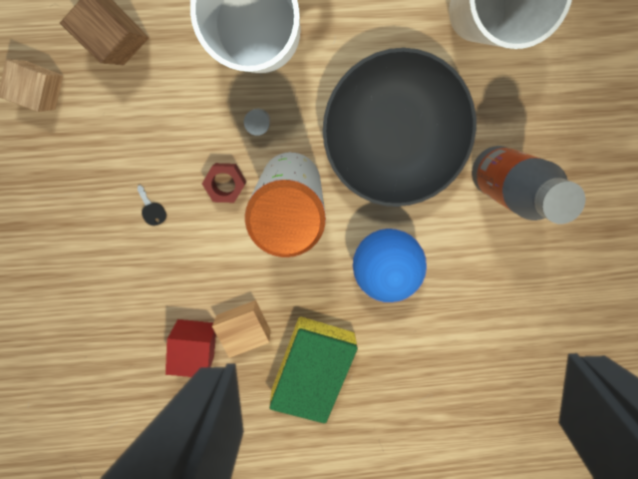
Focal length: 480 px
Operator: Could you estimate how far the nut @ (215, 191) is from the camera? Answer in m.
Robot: roughly 0.43 m
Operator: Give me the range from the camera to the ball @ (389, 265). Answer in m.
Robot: roughly 0.4 m
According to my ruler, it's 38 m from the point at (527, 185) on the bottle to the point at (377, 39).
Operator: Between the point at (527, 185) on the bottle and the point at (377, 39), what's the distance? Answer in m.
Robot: I think there's been a mix-up: it looks like 0.18 m, not 38 m.
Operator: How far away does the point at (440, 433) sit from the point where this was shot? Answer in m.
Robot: roughly 0.53 m
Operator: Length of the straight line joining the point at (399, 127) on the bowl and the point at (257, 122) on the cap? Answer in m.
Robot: roughly 0.12 m
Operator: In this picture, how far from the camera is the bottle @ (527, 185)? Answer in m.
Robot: roughly 0.34 m
